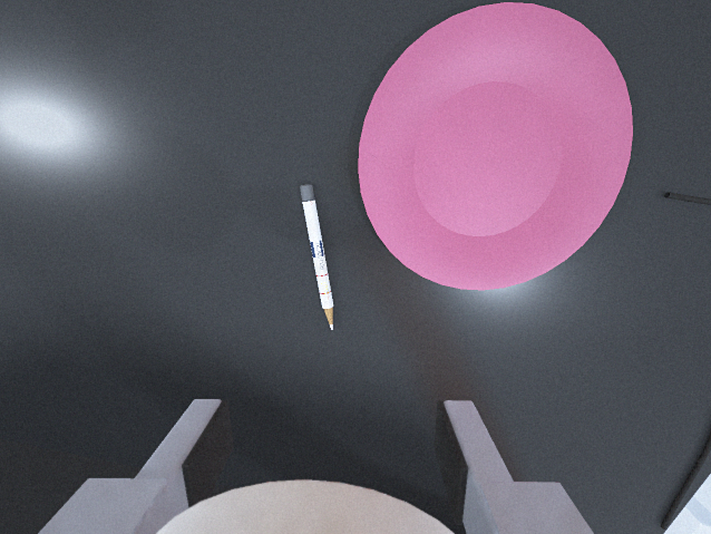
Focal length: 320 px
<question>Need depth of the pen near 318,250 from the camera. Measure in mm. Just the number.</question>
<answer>257</answer>
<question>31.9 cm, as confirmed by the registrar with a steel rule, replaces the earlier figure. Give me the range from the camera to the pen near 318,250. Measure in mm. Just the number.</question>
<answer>319</answer>
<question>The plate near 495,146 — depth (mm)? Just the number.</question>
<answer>297</answer>
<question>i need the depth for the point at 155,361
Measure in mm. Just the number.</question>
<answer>371</answer>
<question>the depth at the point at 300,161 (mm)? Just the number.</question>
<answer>306</answer>
